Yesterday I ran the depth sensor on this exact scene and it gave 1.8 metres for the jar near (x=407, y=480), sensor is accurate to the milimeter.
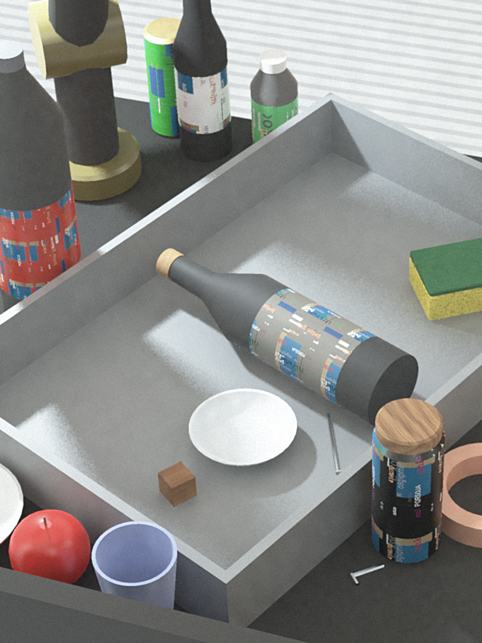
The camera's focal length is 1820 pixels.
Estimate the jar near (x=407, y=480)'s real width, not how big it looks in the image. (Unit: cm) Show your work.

Distance ~ 180.0 cm (as stated)
Opposite edges: (372, 480), (443, 480)
Size in pixels = 443 - 372 = 71 px
Actual size = distance * size in pixels / focal length = 180.0 * 71 / 1820 = 7.0 cm
